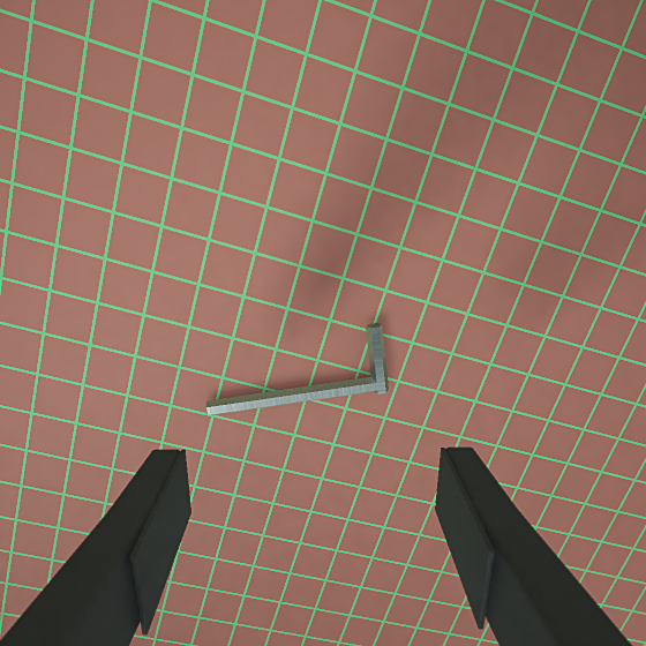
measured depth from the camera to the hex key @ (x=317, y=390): 16.2cm
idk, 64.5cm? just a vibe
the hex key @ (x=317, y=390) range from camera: 16.2cm
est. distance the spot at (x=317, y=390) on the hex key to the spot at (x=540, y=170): 10.5cm
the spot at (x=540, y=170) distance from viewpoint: 15.1cm
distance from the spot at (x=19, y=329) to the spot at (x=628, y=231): 21.1cm
